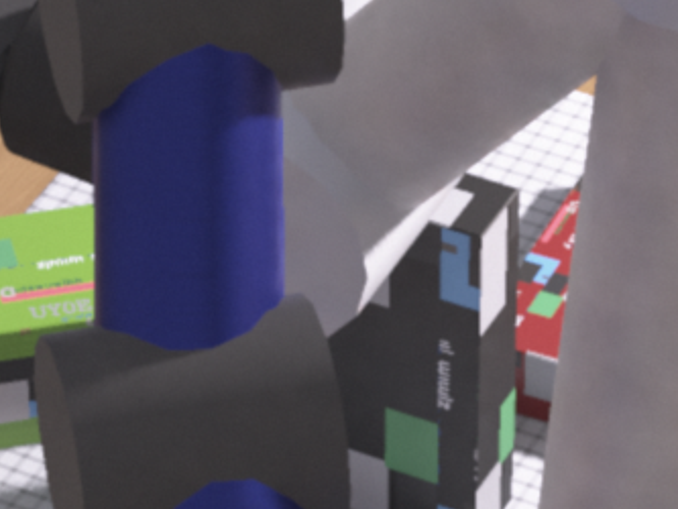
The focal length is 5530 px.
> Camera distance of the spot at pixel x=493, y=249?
2.28 m.
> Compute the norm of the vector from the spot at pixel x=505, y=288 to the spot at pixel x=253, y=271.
0.64 m.
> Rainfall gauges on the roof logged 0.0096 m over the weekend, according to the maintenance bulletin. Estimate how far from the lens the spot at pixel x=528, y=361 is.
2.42 m.
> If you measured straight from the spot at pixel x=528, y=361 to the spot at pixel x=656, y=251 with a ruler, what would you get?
0.44 m.
